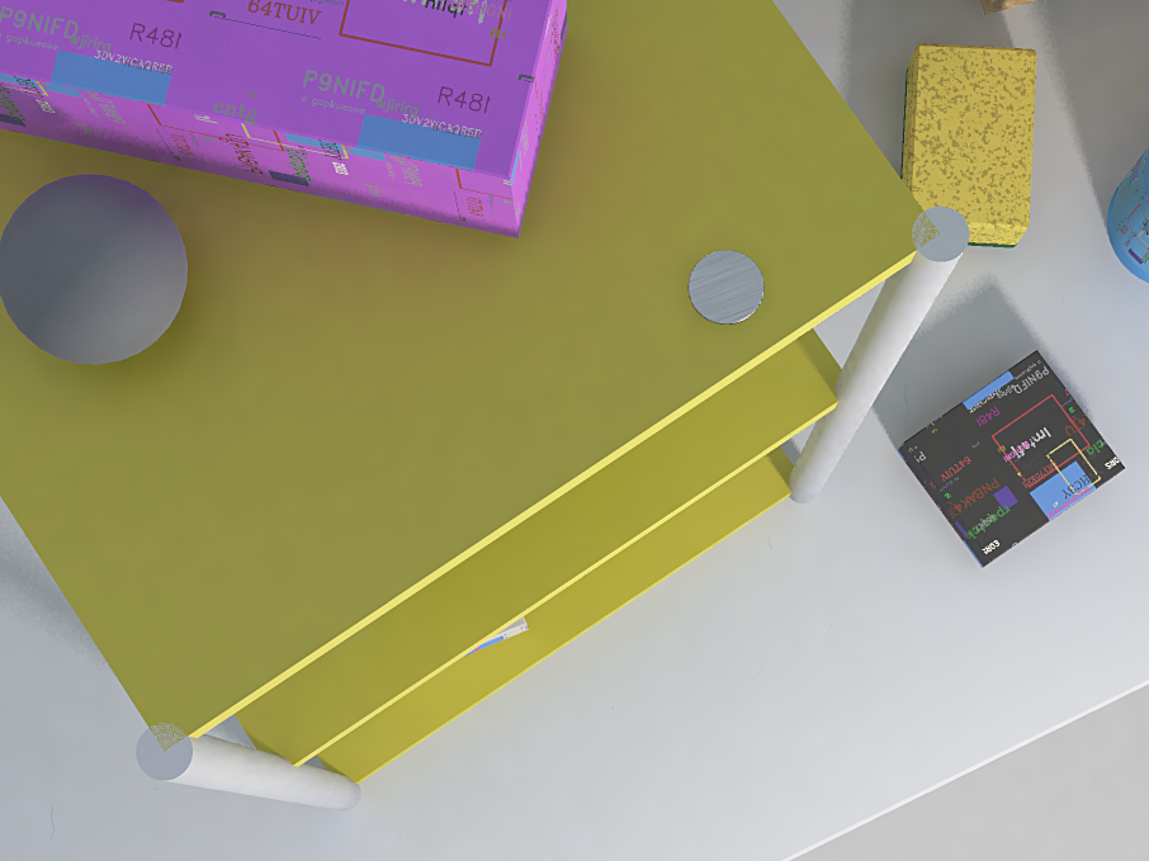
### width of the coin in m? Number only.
0.023

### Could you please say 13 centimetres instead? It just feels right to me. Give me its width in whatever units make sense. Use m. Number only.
0.023

